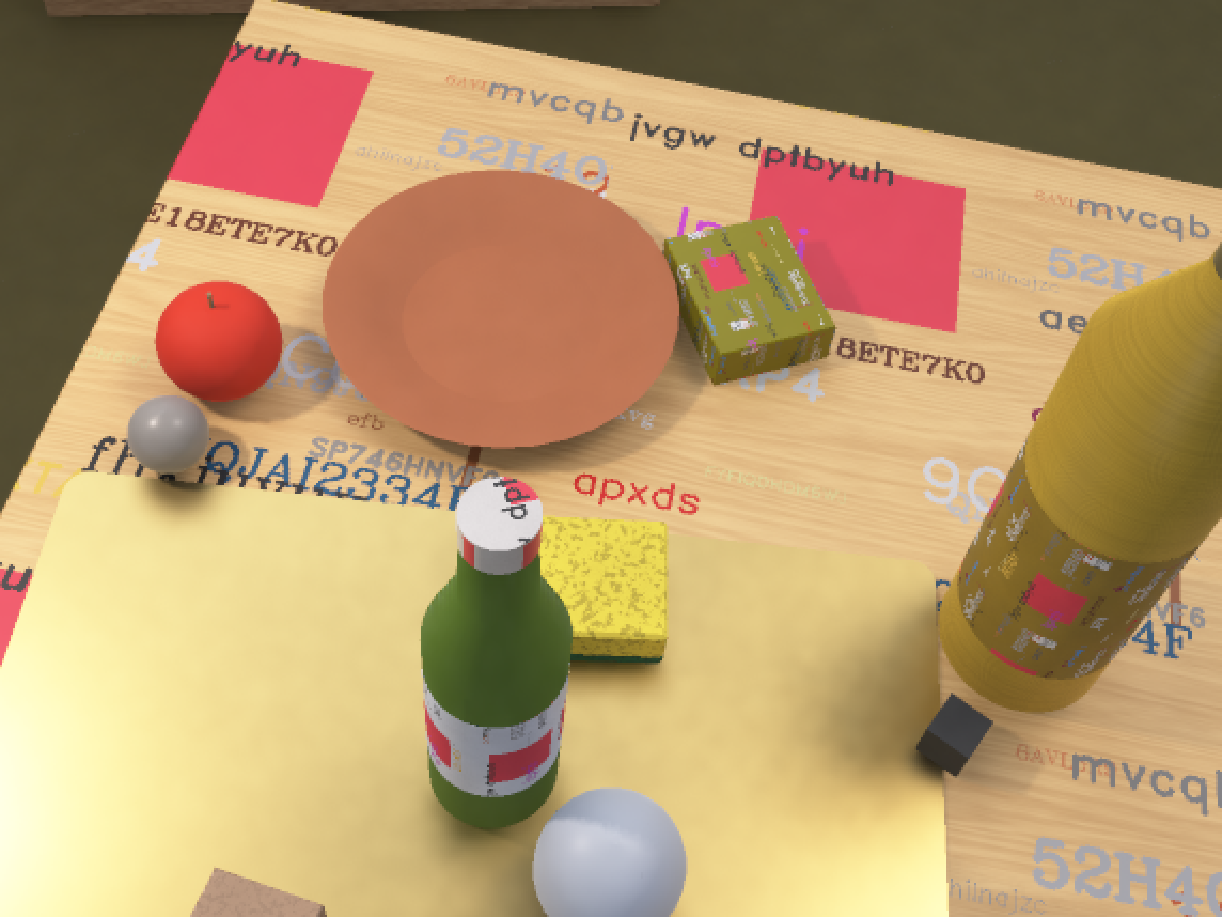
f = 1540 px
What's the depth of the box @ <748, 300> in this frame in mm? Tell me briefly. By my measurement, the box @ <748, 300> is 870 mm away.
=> 870 mm, going by the figure you gave.
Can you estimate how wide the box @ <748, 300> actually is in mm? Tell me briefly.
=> 76 mm
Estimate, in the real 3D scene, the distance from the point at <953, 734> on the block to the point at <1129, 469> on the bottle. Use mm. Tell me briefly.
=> Straight line: 193 mm.
